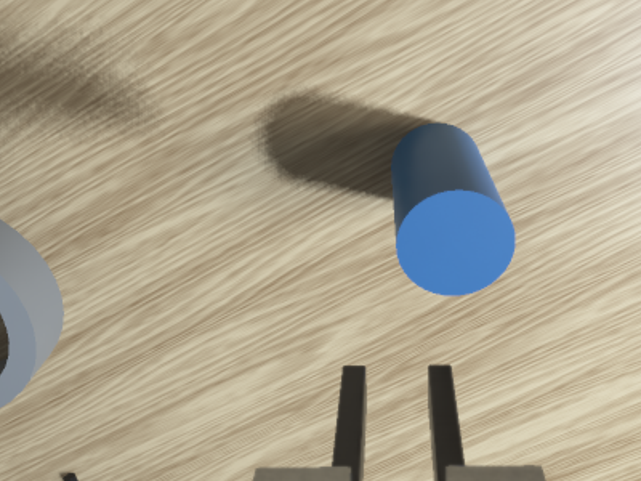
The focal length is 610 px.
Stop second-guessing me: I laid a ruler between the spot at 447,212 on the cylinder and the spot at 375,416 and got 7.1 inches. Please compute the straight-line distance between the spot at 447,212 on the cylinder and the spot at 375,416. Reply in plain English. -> Straight-line distance, the spot at 447,212 on the cylinder to the spot at 375,416: 7.1 inches.
